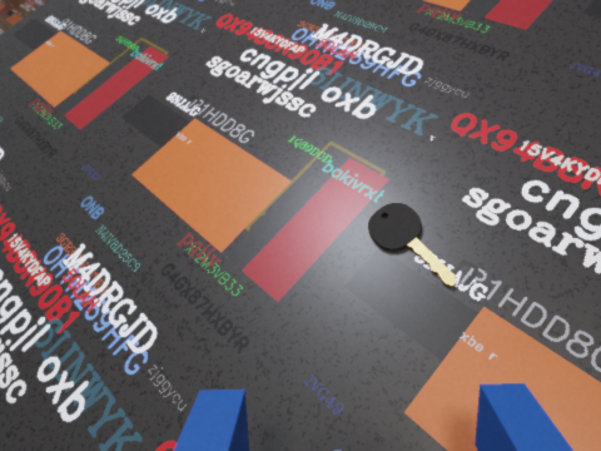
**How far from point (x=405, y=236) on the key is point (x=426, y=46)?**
Roughly 155 mm.

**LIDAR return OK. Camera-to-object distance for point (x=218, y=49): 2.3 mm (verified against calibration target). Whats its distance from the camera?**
2.3 mm can't be right. It looks like about 375 mm.

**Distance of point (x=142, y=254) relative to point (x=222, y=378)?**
Roughly 101 mm.

